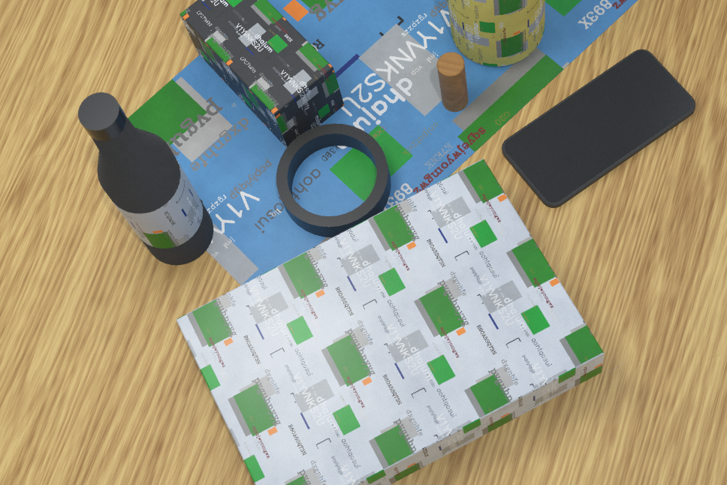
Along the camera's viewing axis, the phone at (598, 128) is 1.142 m out.
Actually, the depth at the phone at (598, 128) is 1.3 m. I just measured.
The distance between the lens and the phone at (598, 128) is 1.3 m.
